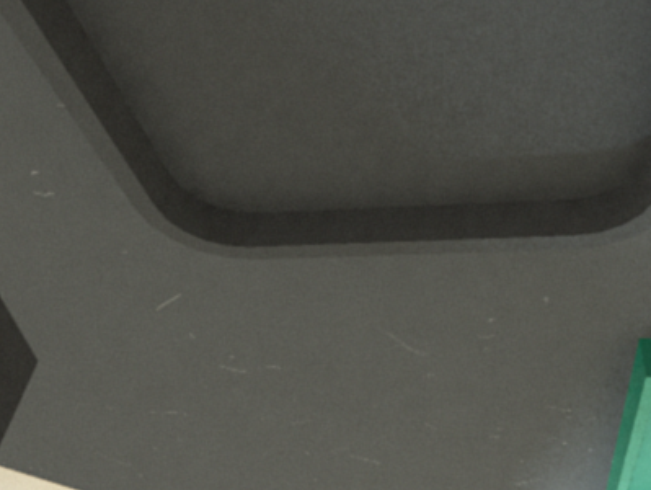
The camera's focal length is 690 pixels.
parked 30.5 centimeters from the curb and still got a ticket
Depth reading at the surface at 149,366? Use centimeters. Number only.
33.7
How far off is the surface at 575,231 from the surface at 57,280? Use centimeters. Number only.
19.7
